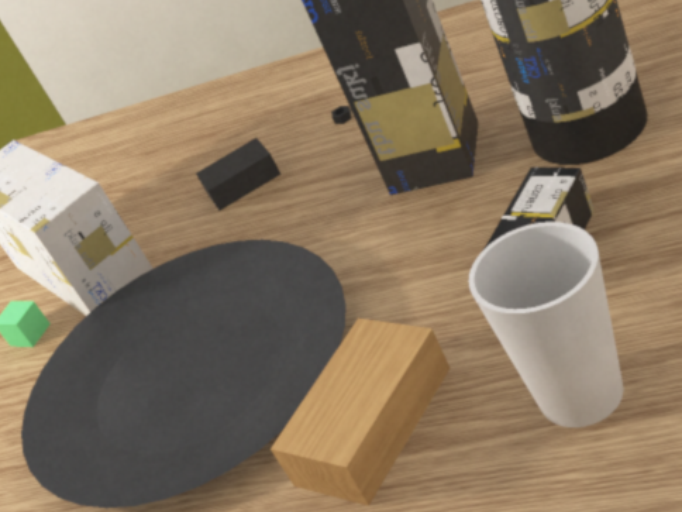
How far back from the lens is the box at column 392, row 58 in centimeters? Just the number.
83
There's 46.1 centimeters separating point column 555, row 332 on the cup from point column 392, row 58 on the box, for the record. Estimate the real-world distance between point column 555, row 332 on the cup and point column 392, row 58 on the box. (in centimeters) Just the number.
46.1
